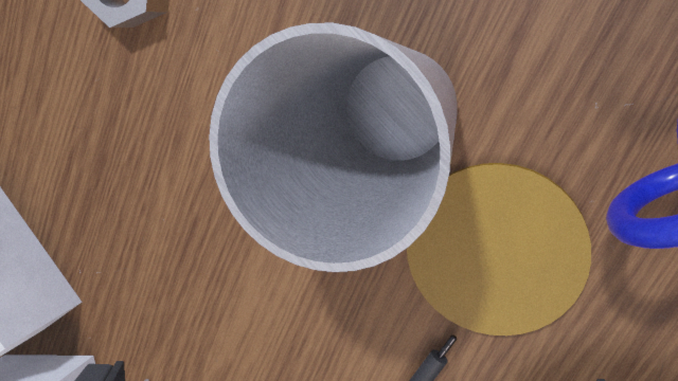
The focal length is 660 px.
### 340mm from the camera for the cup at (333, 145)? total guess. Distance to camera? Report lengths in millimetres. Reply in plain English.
Roughly 294mm from the viewpoint.

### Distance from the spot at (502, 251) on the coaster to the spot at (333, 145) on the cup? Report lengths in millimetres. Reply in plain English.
Estimated: 95mm.

